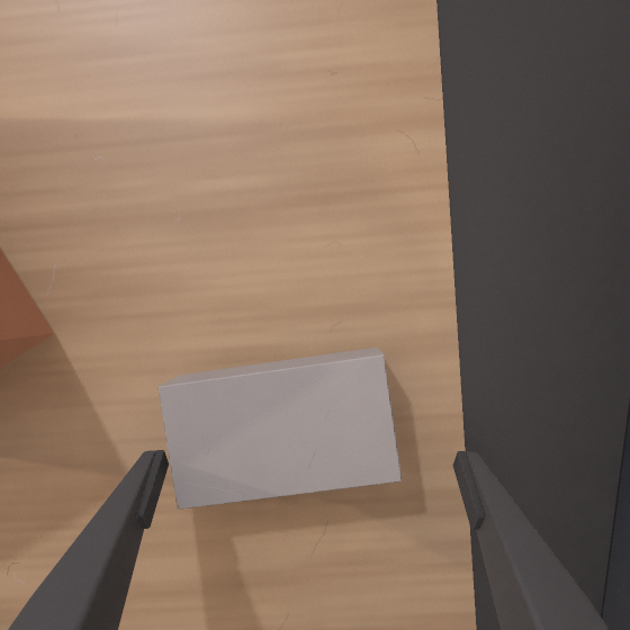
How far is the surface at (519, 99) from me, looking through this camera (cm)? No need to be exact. 13 centimetres
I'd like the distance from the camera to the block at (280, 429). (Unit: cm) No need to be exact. 12 centimetres
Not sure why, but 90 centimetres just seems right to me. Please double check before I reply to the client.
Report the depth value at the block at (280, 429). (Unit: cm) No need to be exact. 12 centimetres
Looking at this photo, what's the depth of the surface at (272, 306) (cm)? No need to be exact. 14 centimetres
